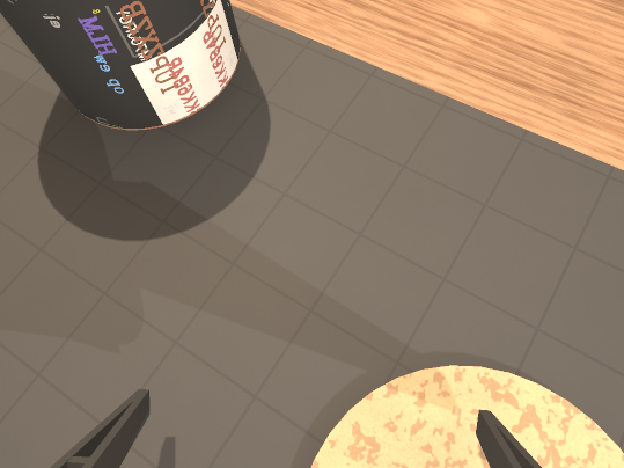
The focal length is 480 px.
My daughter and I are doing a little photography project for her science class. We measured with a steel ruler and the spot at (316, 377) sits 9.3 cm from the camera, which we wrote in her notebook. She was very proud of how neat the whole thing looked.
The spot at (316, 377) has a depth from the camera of 9.3 cm.
